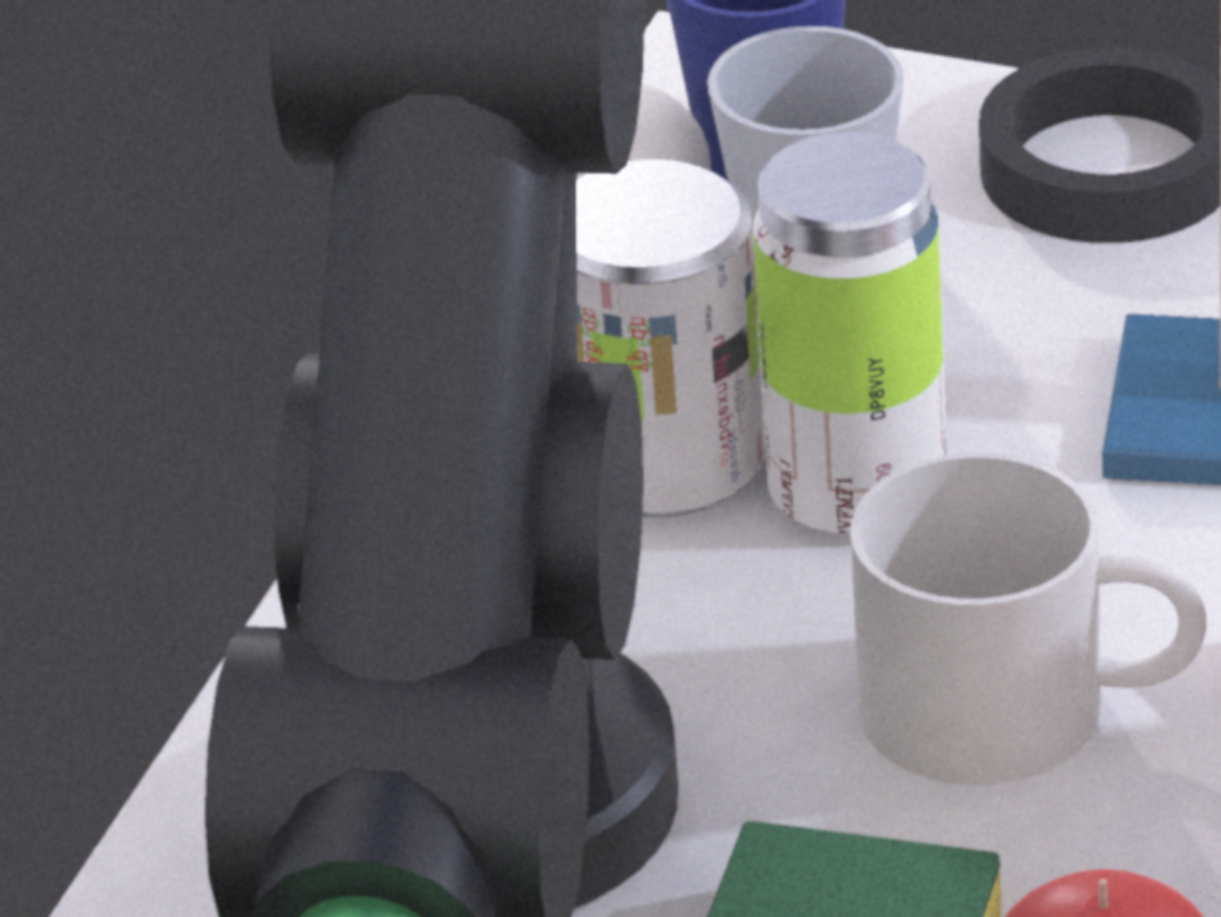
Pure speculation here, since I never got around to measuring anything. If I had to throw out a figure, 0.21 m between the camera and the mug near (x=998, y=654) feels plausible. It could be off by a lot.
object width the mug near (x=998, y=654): 0.12 m
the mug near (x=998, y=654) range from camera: 1.88 m
